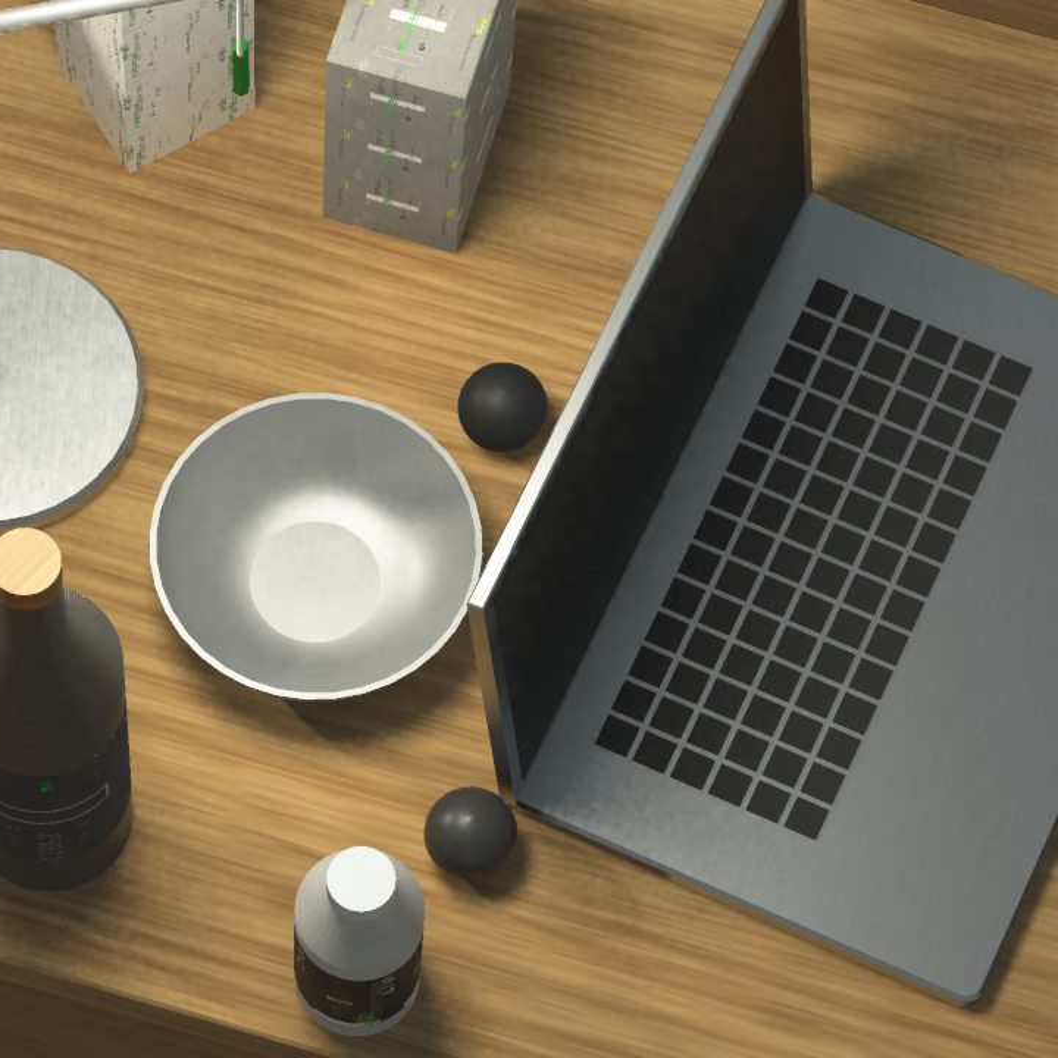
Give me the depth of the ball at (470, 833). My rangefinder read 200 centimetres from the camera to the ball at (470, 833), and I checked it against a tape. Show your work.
Distance = 200.0 cm, as given
Answer: 200.0 cm
